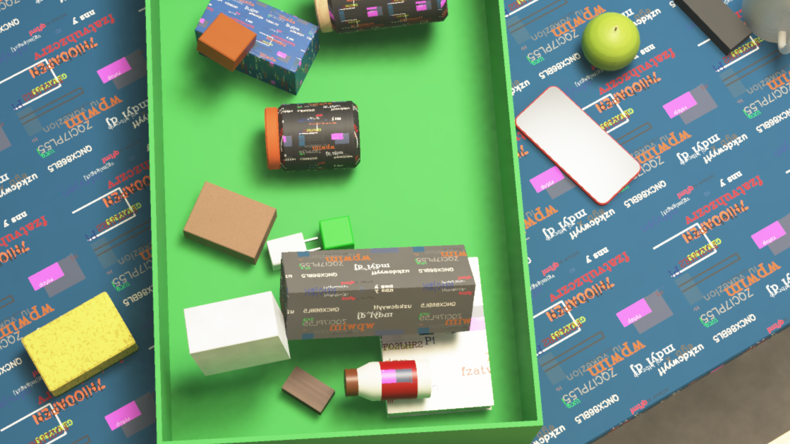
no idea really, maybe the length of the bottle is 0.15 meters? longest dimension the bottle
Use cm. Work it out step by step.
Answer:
Distance ≈ 172.6 cm
Opposite edges: (344, 382), (431, 378)
Span in the image = √((431 − 344)² + (382 − 378)²) = 87 px
Focal length ≈ 1600 px
Physical span = distance × span in the image / focal length = 172.6 × 87 / 1600 = 9.4 cm
